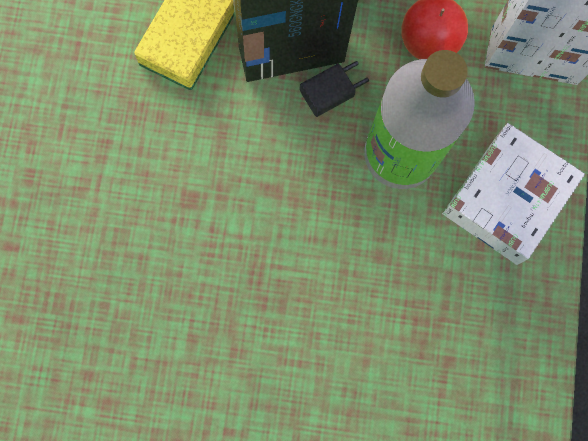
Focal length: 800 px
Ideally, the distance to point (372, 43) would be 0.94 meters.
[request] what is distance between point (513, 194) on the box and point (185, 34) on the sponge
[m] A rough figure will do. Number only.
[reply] 0.33
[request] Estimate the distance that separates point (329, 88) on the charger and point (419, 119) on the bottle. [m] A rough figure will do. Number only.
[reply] 0.16
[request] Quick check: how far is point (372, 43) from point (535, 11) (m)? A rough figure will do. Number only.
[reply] 0.17
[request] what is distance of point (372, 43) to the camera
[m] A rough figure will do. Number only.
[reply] 0.77
